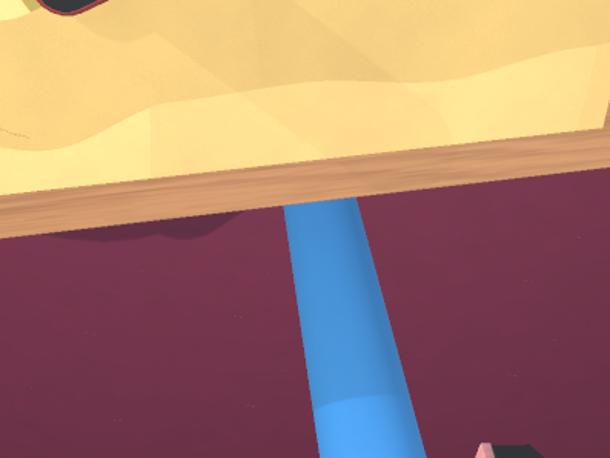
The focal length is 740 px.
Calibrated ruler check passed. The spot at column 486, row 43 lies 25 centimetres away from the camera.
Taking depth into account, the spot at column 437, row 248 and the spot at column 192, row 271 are 39 centimetres apart.
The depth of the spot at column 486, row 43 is 25 centimetres.
